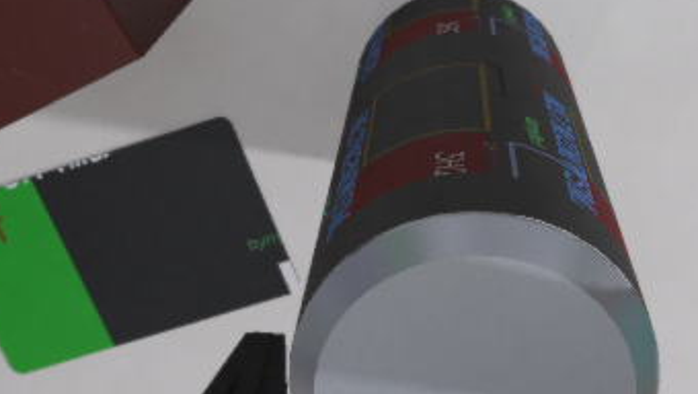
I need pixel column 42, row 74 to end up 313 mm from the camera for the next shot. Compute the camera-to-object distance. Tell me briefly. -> Maybe 231 mm.
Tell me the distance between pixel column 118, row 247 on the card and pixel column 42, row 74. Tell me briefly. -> 81 mm
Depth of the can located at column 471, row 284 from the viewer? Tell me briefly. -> 147 mm.
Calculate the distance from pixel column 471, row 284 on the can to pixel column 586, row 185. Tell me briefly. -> Just about 35 mm.
